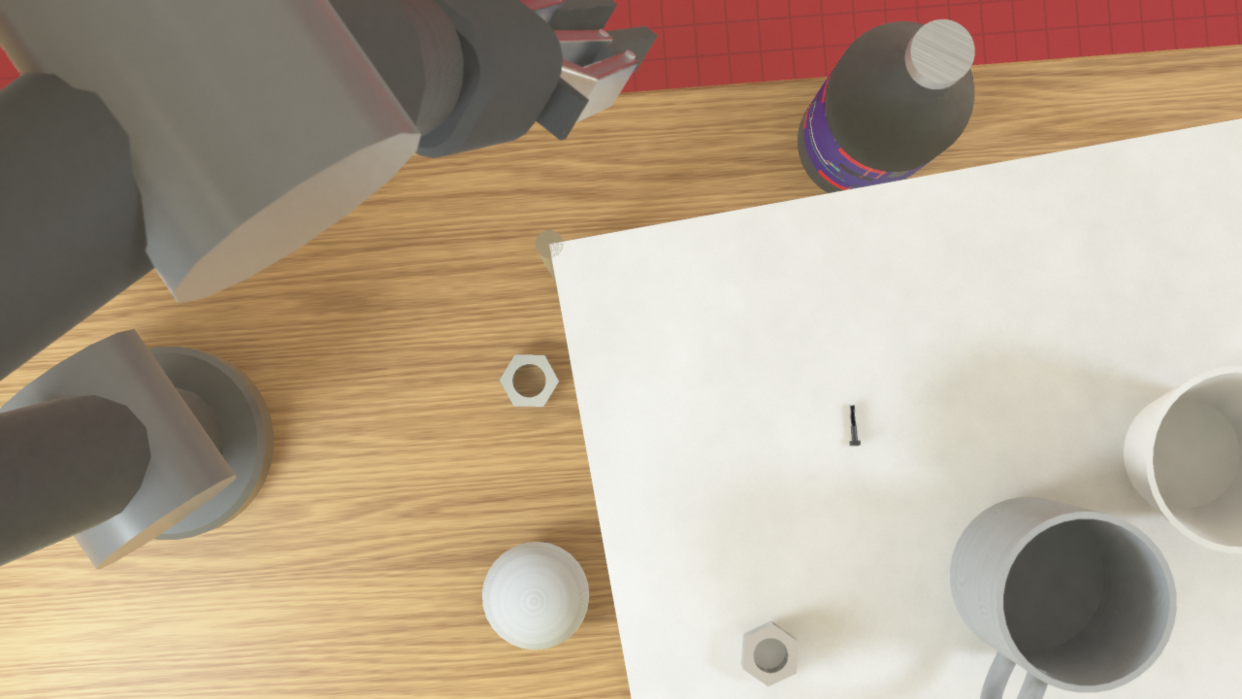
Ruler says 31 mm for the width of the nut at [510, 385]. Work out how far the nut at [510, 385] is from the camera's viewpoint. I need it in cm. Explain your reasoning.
Actual size = 3.1 cm (your figure)
Opposite edges: (500, 379), (559, 382)
Size in the image = √((559 - 500)² + (382 - 379)²) = 59 px
Focal length ≈ 1790 px
Distance from the camera = focal length · actual size / size in the image = 1790 · 3.1 / 59 = 94.1 cm
